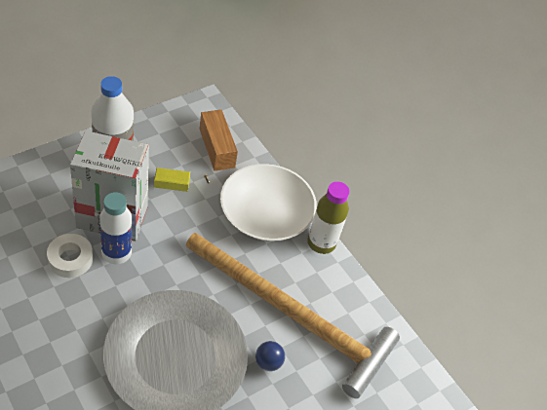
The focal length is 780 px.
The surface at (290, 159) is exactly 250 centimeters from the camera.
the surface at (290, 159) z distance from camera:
250 centimeters
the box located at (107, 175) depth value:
108.7 centimeters
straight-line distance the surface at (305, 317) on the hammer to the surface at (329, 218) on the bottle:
15 centimeters
